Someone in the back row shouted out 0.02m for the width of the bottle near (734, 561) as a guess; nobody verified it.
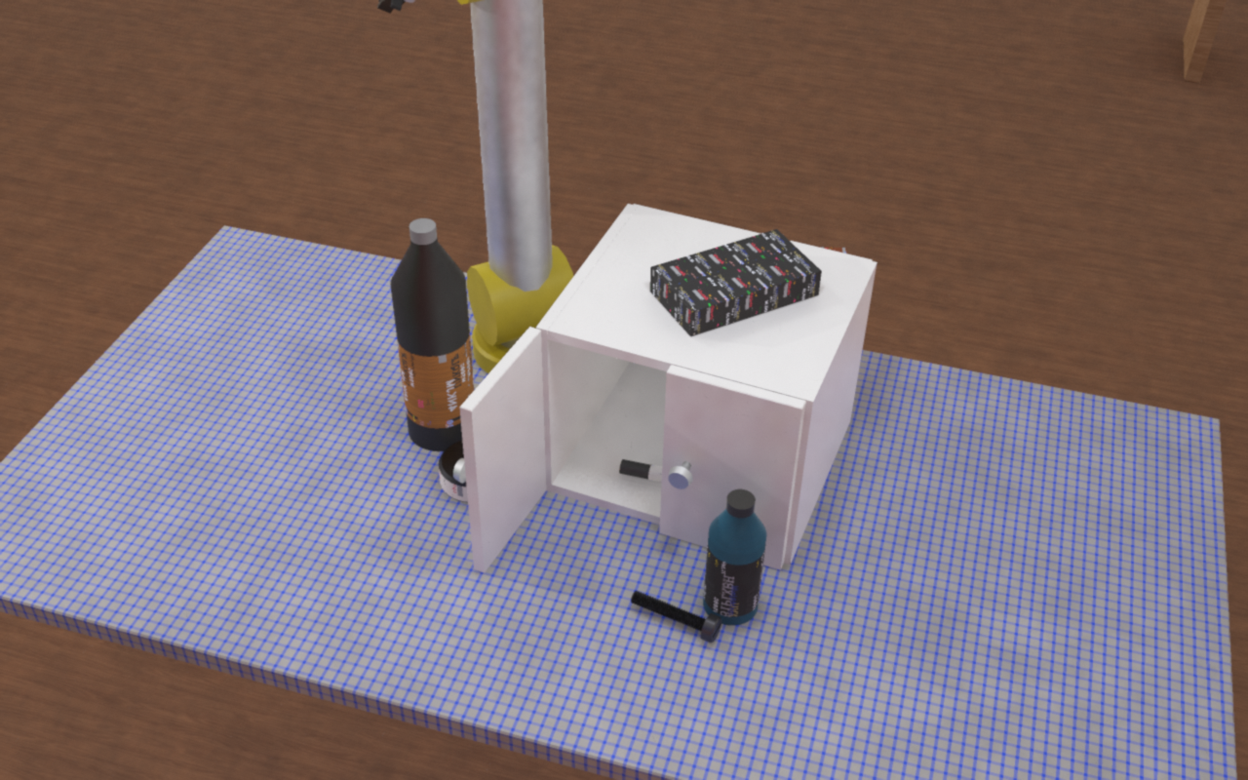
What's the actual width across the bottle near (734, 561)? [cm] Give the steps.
Distance ≈ 143.6 cm
Edges: (707, 554), (763, 560)
Apparent size = sqrt((763 - 707)^2 + (560 - 554)^2) = 56 px
Focal length ≈ 1350 px
Actual size = distance * apparent size / focal length = 143.6 * 56 / 1350 = 6.0 cm
